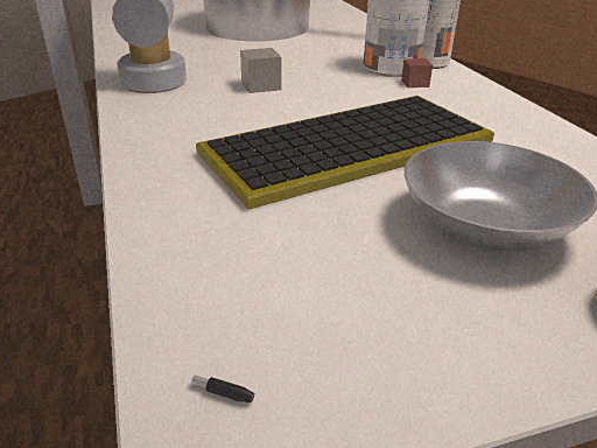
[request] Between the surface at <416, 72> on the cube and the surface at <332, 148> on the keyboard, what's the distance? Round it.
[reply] Approximately 26 centimeters.
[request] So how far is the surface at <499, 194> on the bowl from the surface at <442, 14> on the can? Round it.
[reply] Approximately 39 centimeters.
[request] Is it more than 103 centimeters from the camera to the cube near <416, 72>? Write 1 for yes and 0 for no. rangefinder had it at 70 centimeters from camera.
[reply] 0
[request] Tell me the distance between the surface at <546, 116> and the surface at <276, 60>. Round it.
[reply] 32 centimeters
